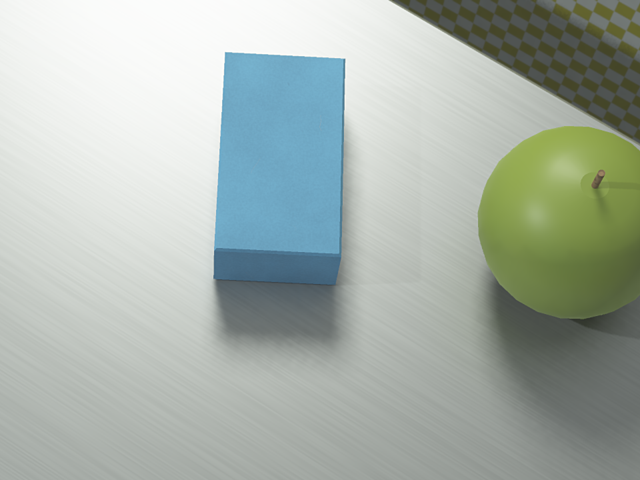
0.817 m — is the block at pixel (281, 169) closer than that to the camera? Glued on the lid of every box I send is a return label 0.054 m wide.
Yes.
